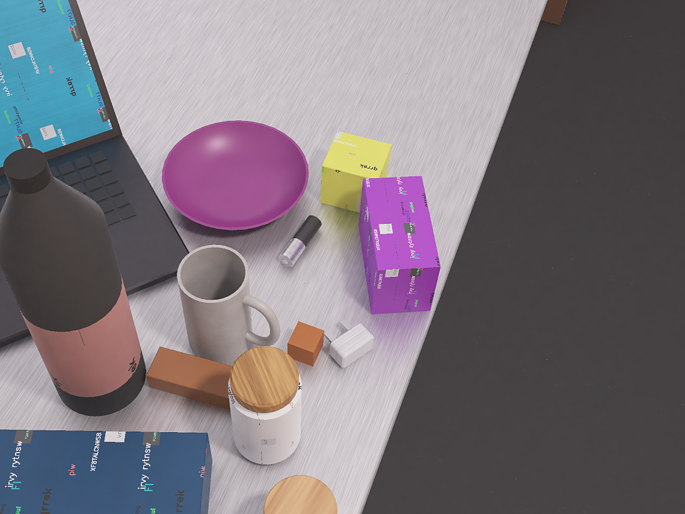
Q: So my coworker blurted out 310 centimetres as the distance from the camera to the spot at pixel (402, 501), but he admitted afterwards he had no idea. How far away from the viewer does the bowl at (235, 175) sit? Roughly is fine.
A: 102 centimetres
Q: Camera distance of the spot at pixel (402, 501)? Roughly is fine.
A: 155 centimetres
